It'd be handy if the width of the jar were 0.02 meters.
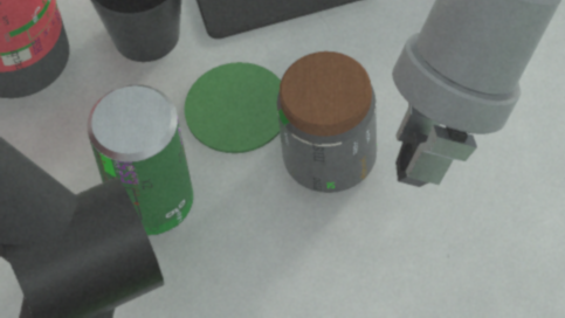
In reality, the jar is 0.07 meters wide.
